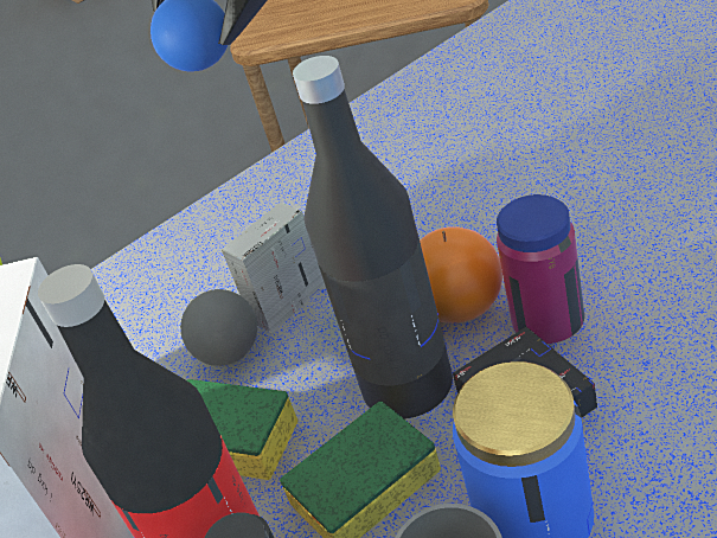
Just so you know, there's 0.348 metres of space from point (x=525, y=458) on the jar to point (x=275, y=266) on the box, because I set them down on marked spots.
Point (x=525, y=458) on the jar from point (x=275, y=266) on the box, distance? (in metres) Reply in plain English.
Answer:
It comes to 0.348 metres.
